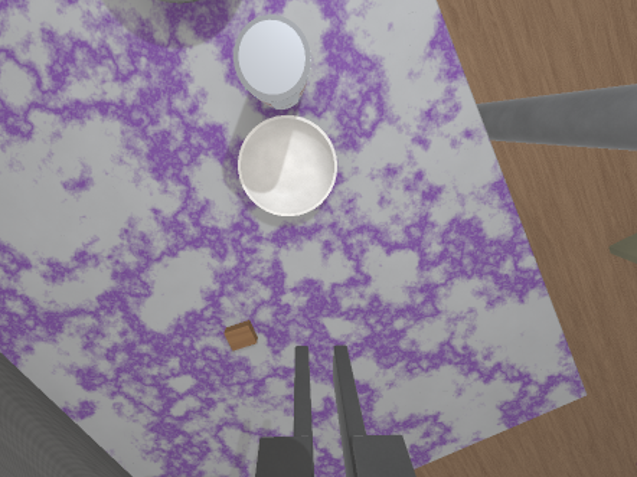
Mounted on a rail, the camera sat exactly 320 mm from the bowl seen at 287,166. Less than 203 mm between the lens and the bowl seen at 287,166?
No
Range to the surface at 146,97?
The camera is 297 mm from the surface at 146,97.
